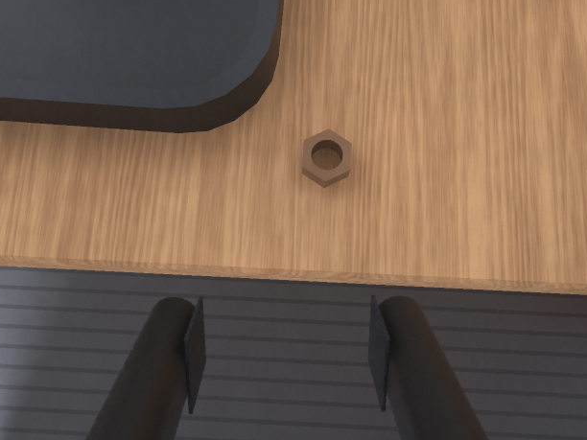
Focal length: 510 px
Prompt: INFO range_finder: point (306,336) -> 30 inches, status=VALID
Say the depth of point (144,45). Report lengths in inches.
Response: It's 7.4 inches away.

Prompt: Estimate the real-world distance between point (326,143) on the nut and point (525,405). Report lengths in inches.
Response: It comes to 27.9 inches.

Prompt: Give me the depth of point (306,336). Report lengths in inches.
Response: It's 30 inches.

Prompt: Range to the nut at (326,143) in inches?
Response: It's 7 inches away.

